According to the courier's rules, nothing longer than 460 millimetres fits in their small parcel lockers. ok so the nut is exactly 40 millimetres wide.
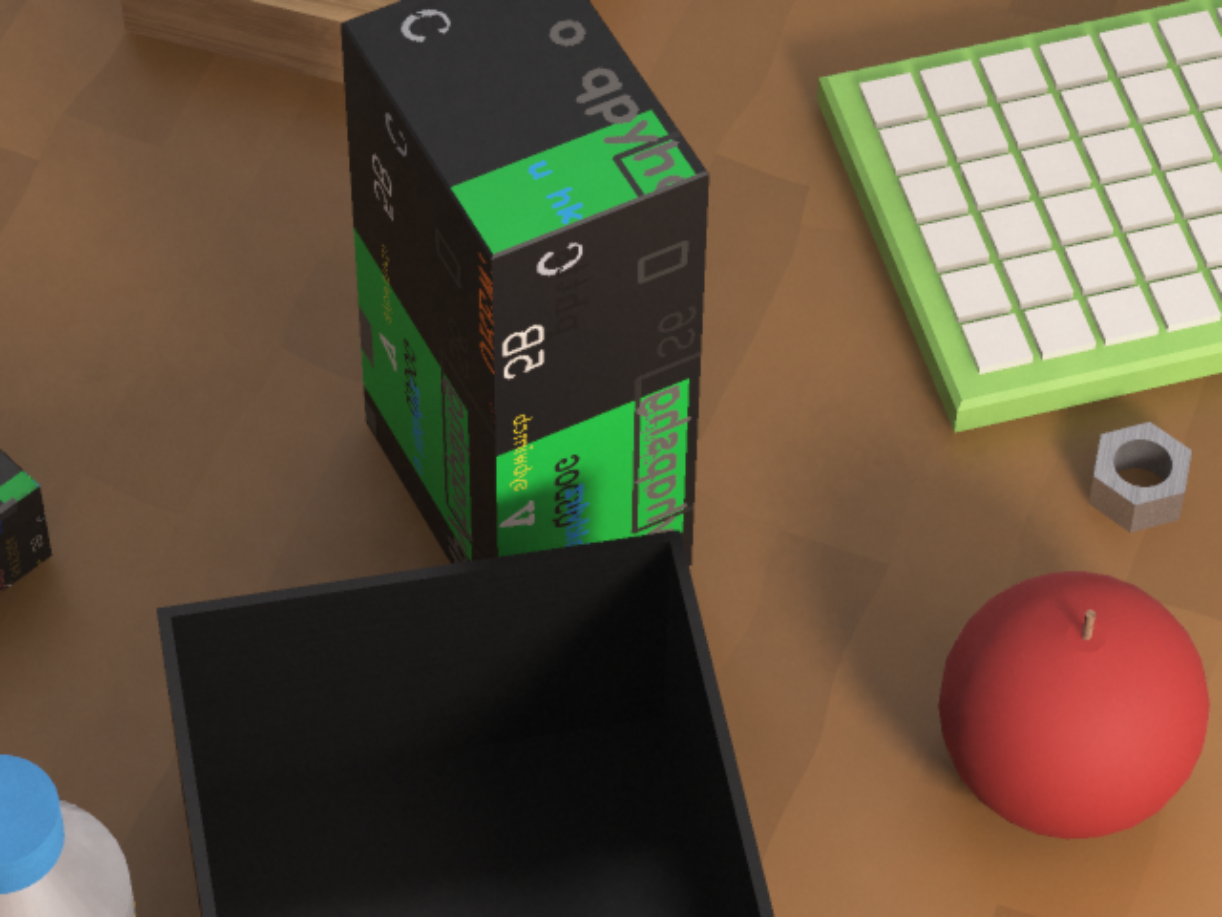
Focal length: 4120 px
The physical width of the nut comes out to 40 millimetres.
